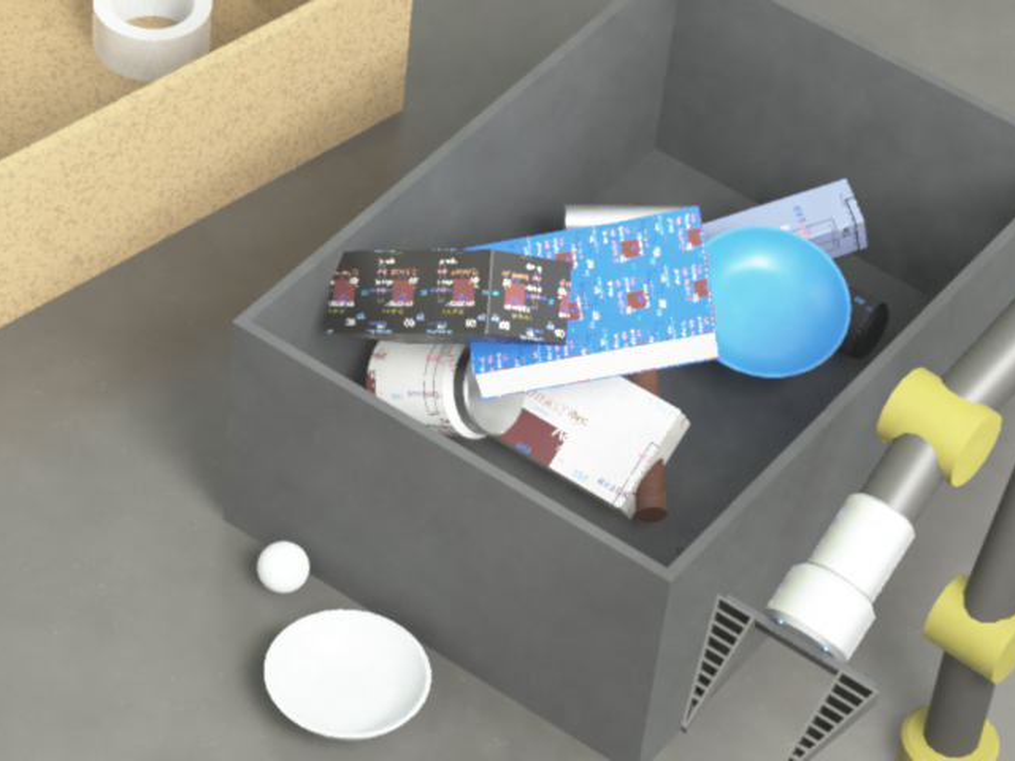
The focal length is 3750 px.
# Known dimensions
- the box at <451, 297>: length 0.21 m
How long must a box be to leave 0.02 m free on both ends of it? It works out to 0.25 m.
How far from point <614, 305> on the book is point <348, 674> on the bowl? It comes to 0.39 m.
